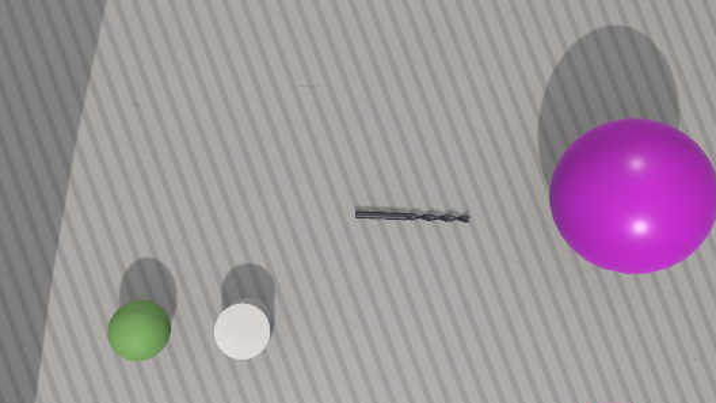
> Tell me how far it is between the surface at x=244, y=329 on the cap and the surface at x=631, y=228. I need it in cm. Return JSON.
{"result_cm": 16.7}
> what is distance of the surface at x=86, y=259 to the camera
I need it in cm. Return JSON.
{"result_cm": 29.6}
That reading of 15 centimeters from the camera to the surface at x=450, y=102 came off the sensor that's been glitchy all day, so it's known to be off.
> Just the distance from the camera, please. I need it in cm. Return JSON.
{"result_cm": 30.1}
